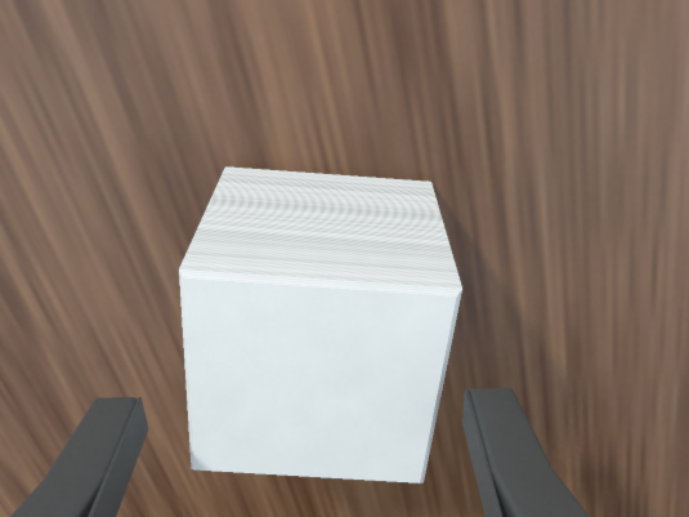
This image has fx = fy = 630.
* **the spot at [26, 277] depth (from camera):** 18 centimetres
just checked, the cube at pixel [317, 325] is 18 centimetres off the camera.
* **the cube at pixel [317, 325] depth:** 18 centimetres
